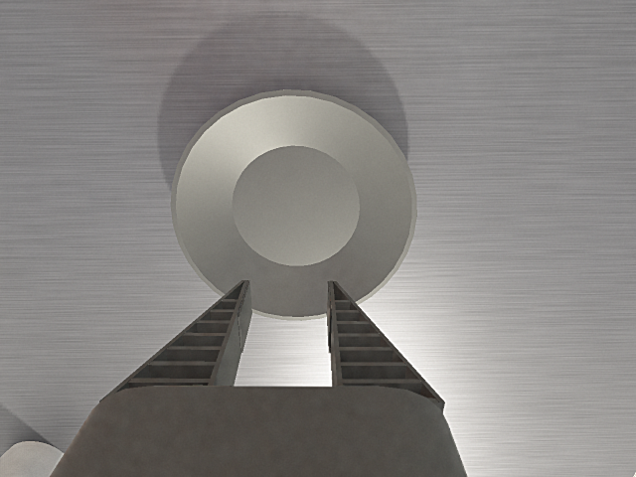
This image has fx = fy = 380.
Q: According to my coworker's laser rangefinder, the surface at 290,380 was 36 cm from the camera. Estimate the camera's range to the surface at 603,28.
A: Along the camera's viewing axis, the surface at 603,28 is 24 cm out.
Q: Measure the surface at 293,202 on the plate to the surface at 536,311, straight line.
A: The surface at 293,202 on the plate and the surface at 536,311 are 23.1 cm apart.
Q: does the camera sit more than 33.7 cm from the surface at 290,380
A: Yes
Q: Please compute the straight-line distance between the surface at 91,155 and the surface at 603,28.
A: The straight-line distance between the surface at 91,155 and the surface at 603,28 is 35.1 cm.
